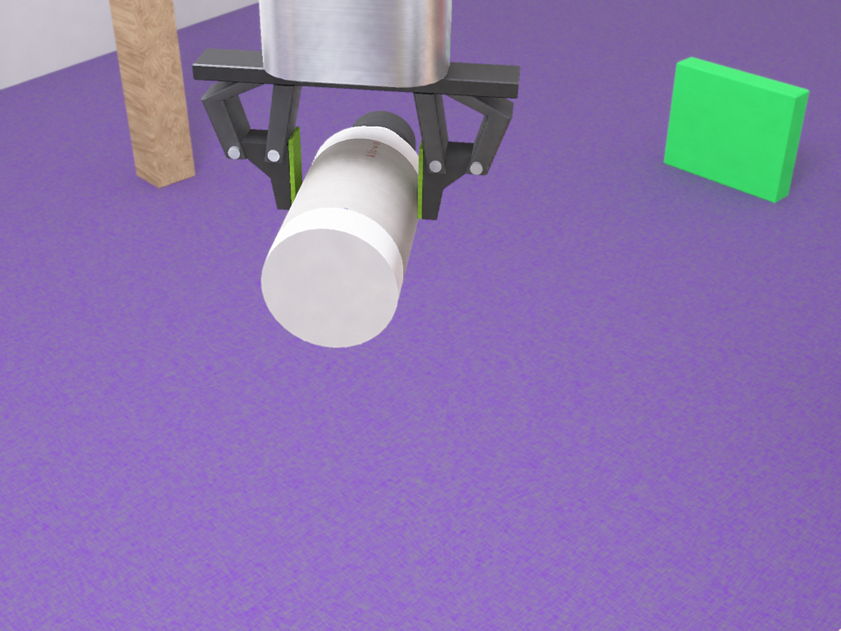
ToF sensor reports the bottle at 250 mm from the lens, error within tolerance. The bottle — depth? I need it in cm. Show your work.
Depth = 25.0 cm, as given
No estimate is needed, so the answer is 25.0 cm.
